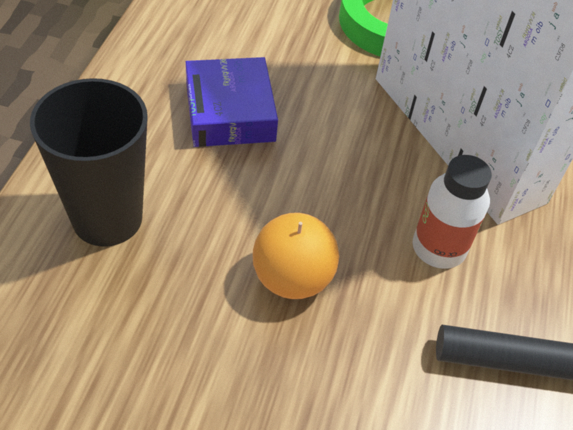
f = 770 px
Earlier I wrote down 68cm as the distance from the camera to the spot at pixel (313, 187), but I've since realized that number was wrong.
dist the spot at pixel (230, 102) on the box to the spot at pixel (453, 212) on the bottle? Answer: 21.2cm
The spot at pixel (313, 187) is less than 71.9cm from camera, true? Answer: yep
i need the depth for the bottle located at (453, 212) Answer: 53.3cm
